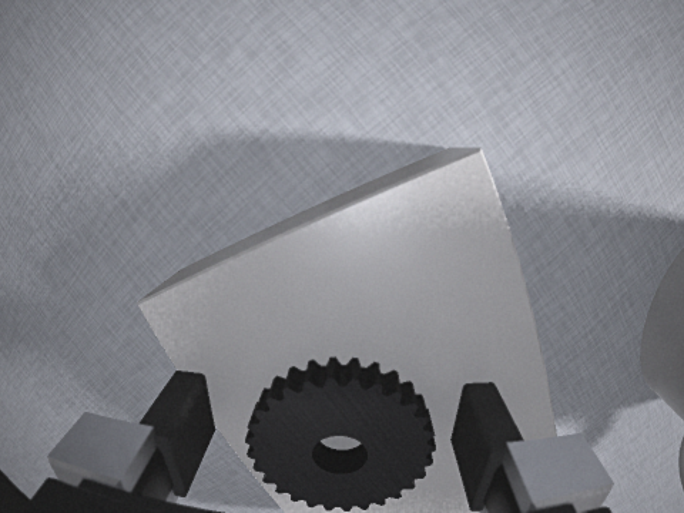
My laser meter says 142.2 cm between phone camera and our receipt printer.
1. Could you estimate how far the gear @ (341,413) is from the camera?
9.5 cm.
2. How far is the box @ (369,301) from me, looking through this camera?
I'd estimate 9.8 cm.
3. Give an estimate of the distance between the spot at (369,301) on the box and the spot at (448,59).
~8.1 cm
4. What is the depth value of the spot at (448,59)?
11.1 cm from the camera.
